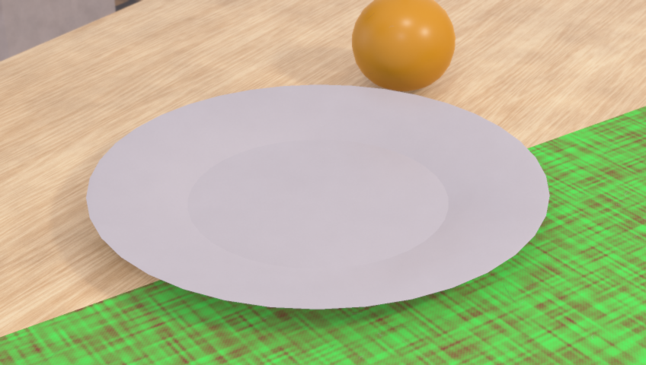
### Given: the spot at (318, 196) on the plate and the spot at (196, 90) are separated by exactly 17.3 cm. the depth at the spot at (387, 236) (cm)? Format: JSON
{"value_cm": 58.8}

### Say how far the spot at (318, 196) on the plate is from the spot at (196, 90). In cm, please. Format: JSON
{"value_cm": 17.3}

